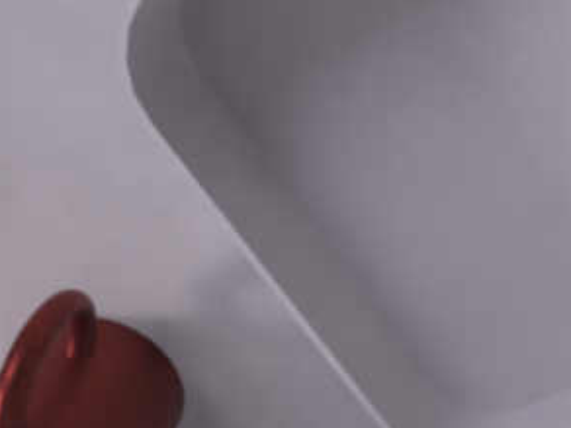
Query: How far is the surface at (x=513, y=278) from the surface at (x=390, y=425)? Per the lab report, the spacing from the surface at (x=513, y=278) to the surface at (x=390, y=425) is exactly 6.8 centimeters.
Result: 6.8 centimeters
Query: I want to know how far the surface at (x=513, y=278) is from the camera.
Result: 30.7 centimeters
